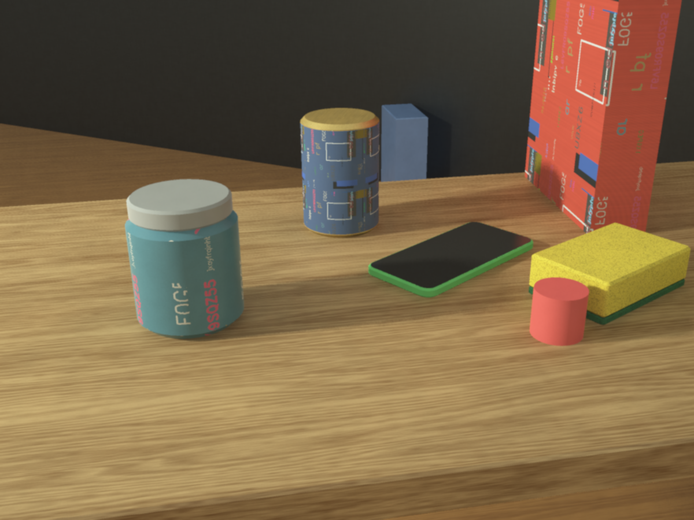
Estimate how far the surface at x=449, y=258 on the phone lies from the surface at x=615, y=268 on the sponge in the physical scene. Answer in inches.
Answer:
Going straight from the surface at x=615, y=268 on the sponge to the surface at x=449, y=258 on the phone covers 5.6 inches.
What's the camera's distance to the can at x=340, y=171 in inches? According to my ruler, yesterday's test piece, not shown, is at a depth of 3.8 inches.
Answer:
Seen from the camera, the can at x=340, y=171 lies at a depth of 28 inches.
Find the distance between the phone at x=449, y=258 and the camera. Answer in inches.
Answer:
The phone at x=449, y=258 sits 26.5 inches from the camera.
